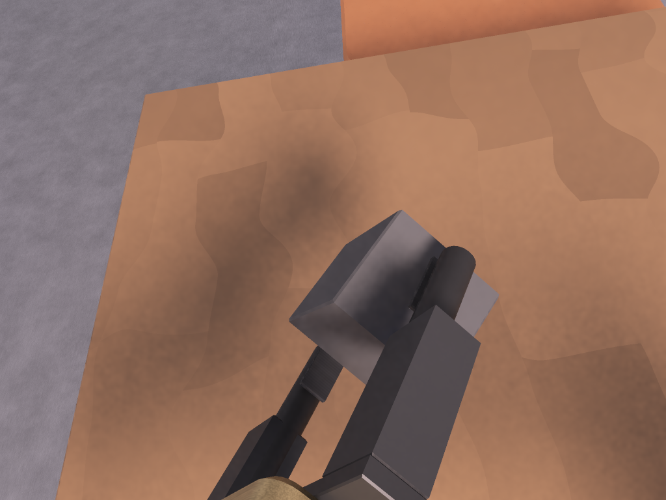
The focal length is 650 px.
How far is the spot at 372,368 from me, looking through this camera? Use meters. 0.254
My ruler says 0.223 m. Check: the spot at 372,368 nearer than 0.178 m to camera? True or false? False.
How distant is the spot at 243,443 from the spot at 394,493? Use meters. 0.113
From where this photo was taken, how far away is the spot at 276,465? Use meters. 0.211
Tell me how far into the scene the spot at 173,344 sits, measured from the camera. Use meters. 0.393
